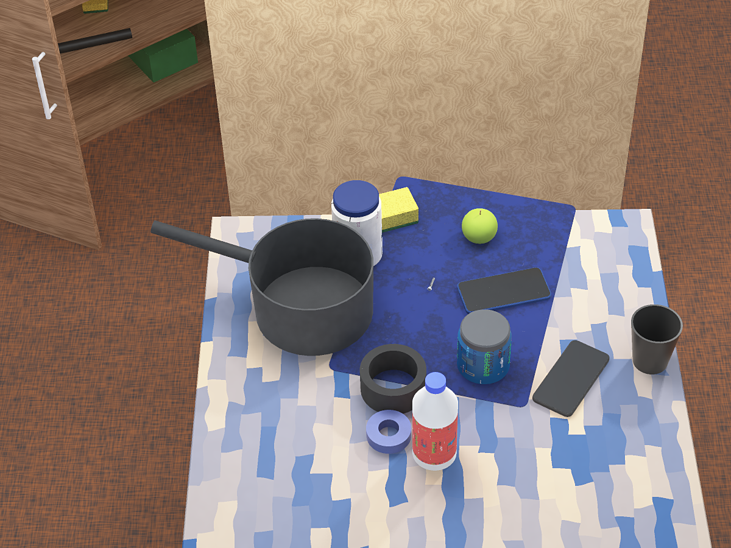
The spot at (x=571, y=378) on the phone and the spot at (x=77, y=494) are 1.1 meters apart.
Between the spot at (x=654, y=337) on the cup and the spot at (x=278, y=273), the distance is 0.6 meters.
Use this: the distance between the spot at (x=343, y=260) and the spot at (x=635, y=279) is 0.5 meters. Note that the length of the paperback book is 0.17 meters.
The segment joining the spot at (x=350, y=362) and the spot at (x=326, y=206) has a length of 0.7 meters.
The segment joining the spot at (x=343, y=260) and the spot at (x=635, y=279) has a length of 0.5 meters.
